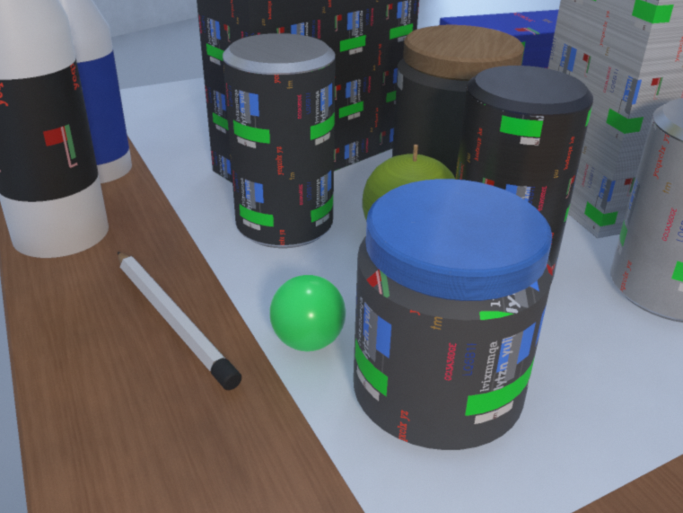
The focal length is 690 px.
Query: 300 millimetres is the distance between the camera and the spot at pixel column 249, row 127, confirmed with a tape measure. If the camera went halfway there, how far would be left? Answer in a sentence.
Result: That would be 150 millimetres.
